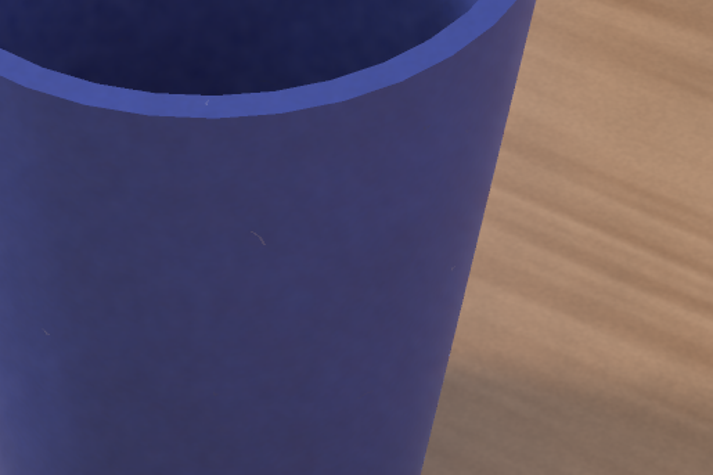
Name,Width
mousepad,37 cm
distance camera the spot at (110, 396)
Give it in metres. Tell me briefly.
Maybe 0.324 metres.

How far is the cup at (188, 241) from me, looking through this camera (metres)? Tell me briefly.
Roughly 0.302 metres from the viewpoint.

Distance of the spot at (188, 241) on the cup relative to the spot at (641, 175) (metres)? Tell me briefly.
That's roughly 0.122 metres.

